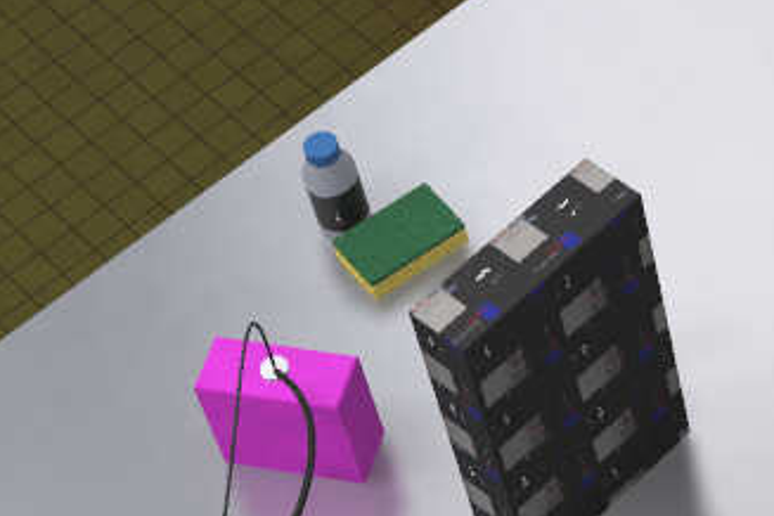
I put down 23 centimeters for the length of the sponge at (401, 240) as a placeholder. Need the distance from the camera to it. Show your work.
Actual size ≈ 10.3 cm
Opposite edges: (351, 272), (450, 209)
Apparent size = √((450 - 351)² + (272 - 209)²) = 117 px
Focal length ≈ 3050 px
Distance = focal length × actual size / apparent size = 3050 × 10.3 / 117 = 268.5 cm
